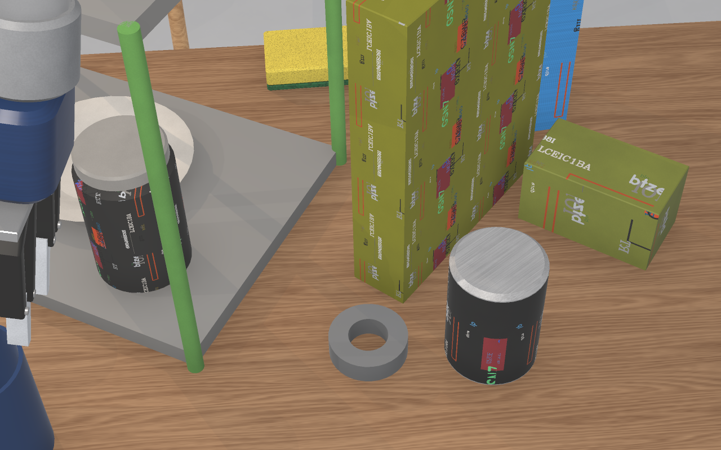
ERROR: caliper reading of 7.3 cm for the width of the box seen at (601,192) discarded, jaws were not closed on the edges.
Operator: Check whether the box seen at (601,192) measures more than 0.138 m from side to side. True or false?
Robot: False.
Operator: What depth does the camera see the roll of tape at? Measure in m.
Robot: 0.914 m.
